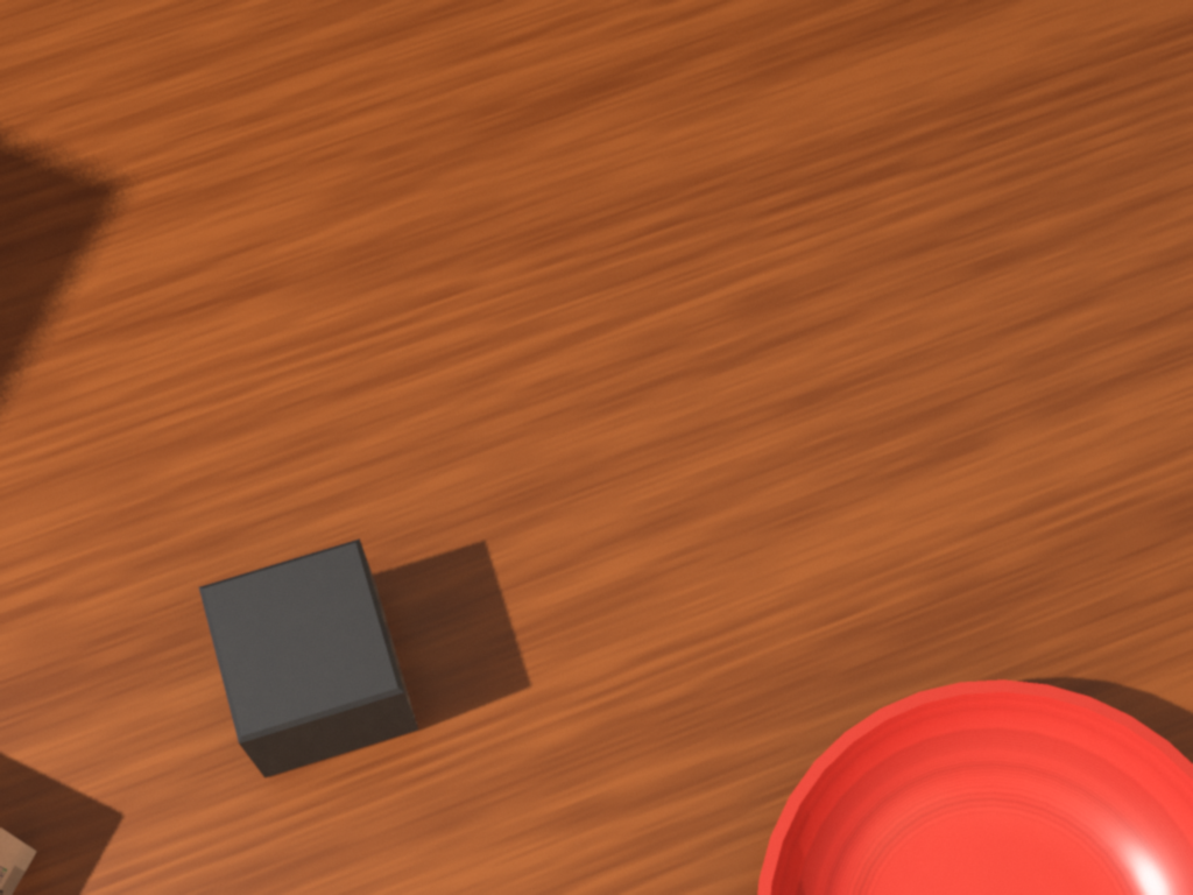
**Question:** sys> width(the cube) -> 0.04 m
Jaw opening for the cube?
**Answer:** 0.04 m

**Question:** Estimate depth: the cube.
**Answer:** 0.458 m

